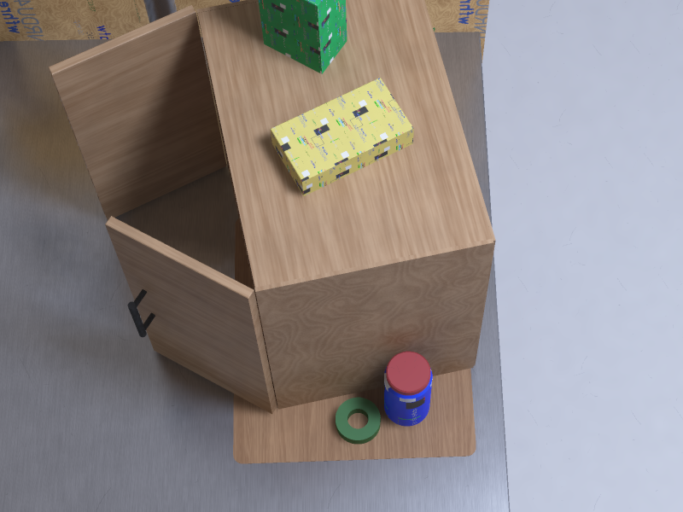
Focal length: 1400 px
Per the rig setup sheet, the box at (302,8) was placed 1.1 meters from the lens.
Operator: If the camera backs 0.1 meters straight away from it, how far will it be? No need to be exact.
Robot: 1.2 meters
